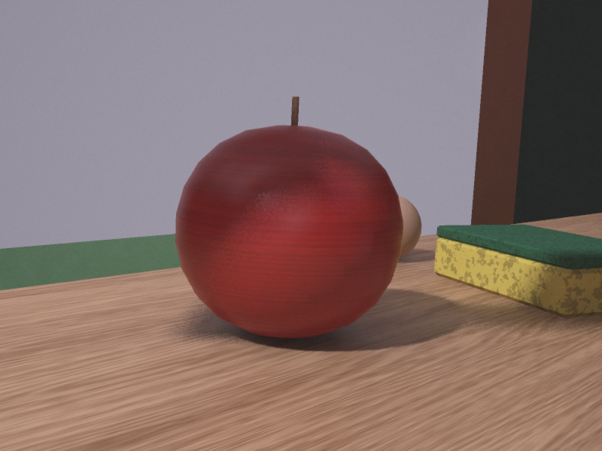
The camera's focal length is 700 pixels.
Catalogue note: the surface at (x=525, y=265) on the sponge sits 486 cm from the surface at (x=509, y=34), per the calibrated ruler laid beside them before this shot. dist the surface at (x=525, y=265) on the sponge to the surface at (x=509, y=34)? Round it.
486 cm
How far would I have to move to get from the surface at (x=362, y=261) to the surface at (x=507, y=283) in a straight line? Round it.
13 cm
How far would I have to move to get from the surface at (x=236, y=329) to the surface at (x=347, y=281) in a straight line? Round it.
5 cm
